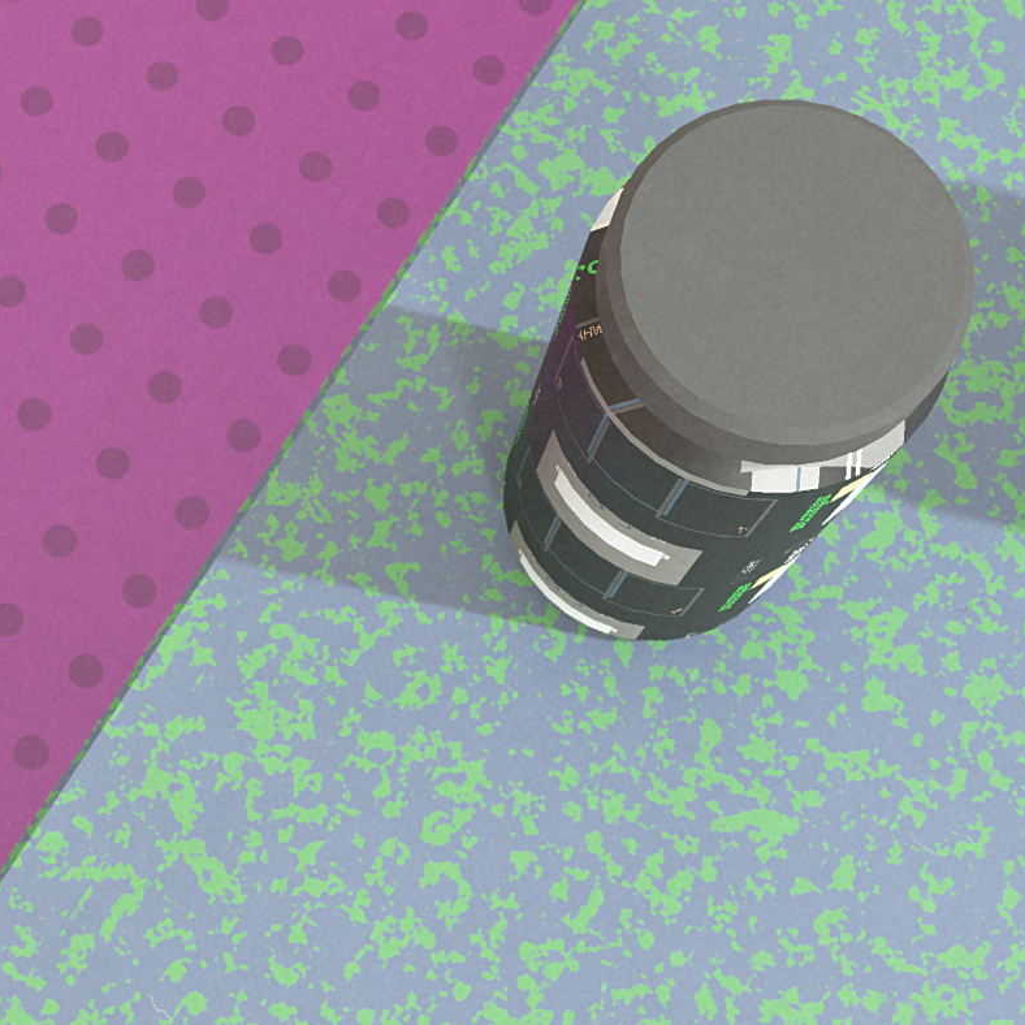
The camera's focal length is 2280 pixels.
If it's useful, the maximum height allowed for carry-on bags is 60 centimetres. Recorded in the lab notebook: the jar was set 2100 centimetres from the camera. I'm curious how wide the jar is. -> ~5.8 centimetres
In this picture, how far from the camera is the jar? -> It looks closer to 34.4 centimetres, so I'd double-check that 2100 centimetres.
